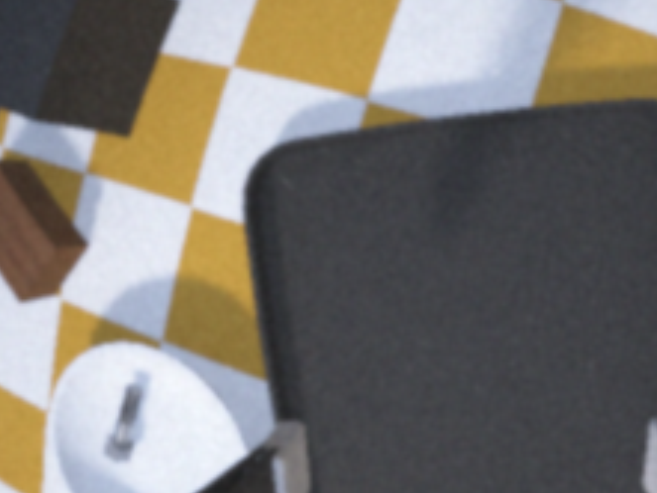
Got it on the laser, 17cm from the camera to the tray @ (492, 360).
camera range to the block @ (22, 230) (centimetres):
19
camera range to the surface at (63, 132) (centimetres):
21
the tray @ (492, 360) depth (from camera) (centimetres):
17
